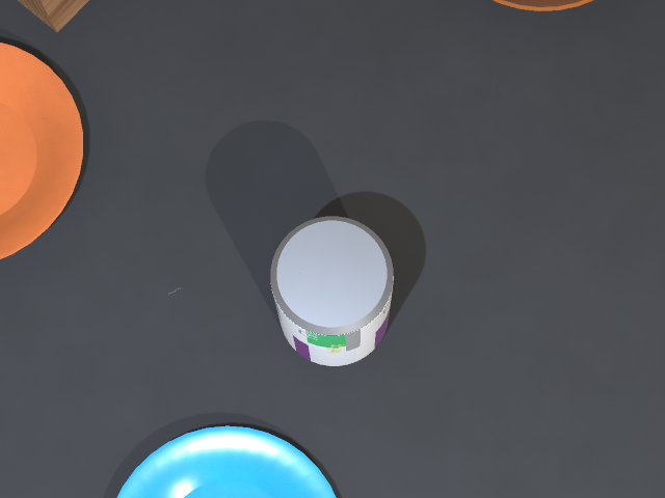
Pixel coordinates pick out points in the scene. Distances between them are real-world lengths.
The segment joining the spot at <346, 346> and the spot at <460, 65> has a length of 24.4 cm.
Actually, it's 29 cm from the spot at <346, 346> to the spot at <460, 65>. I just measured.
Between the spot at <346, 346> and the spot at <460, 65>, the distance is 29 cm.
